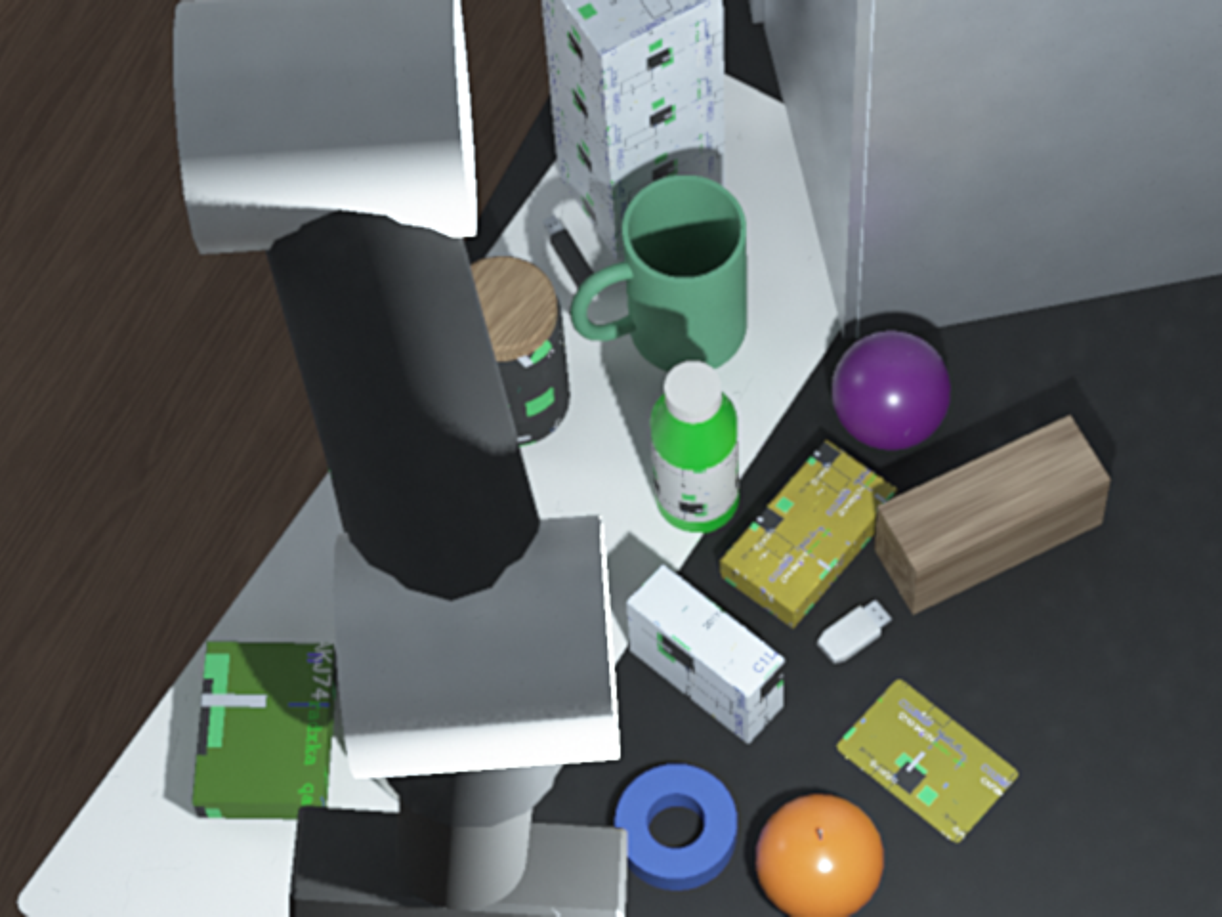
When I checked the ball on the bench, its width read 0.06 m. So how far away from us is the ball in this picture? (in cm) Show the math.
True size = 6.0 cm, as given
Edges: (833, 391), (949, 391)
Size in pixels = 949 - 833 = 116 px
Focal length ~ 3650 px
Depth = focal length * true size / size in pixels = 3650 * 6.0 / 116 = 188.8 cm
